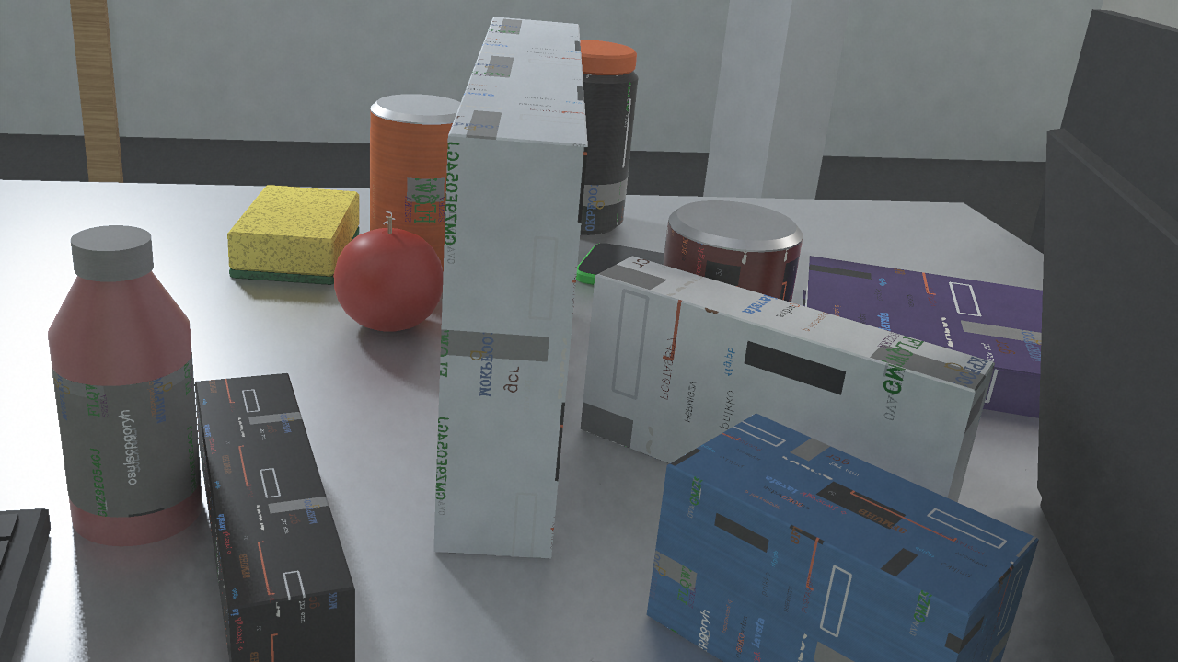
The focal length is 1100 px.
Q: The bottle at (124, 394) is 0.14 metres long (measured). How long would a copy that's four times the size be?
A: 0.56 metres
